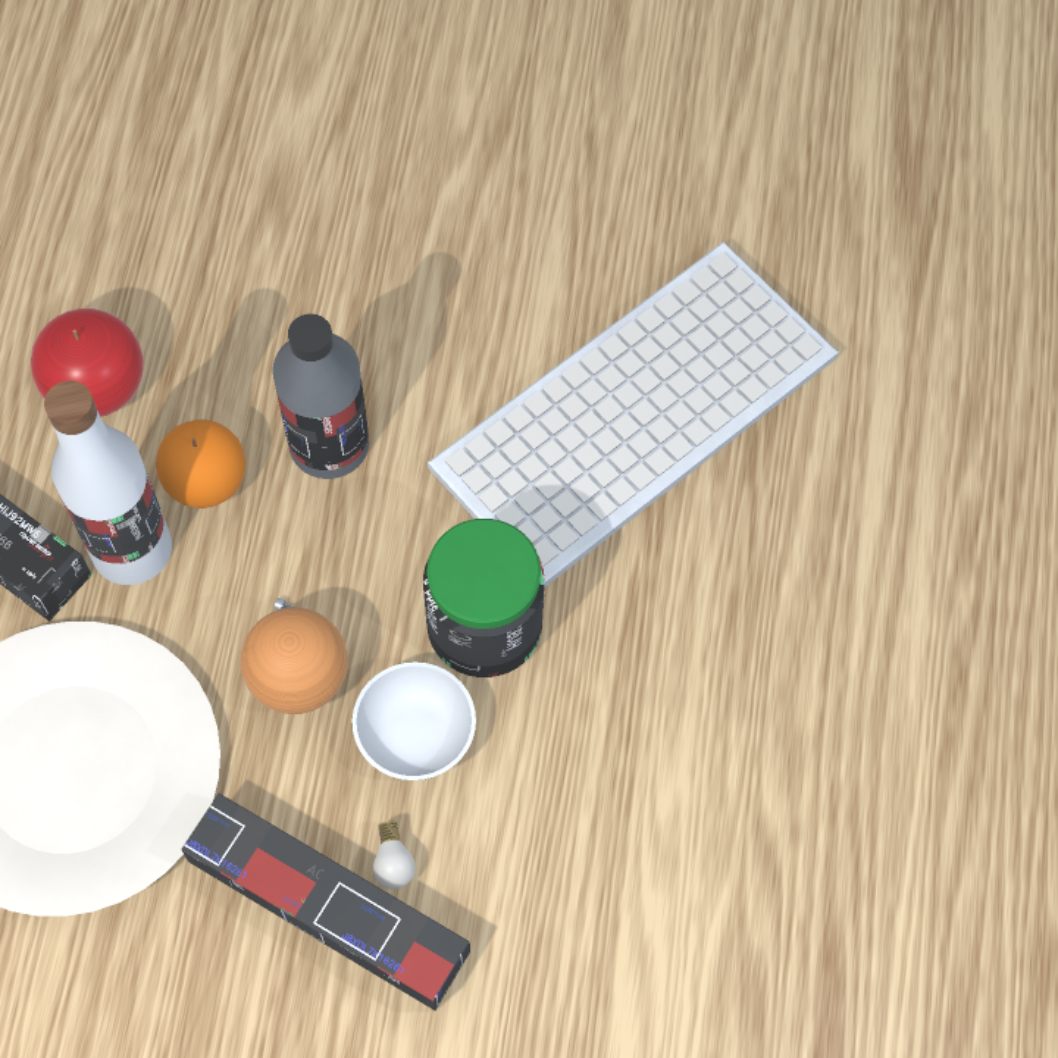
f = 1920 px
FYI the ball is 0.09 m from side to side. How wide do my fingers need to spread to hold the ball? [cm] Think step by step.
Actual span = 9.0 cm (given)
So the width is 9.0 cm.
